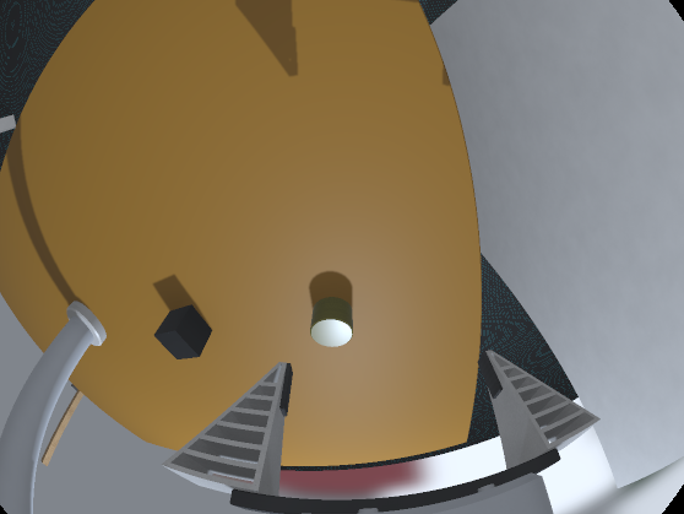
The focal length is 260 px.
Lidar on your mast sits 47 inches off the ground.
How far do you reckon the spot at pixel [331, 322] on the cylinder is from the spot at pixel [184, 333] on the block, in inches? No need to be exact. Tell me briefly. About 6 inches, straight-line.
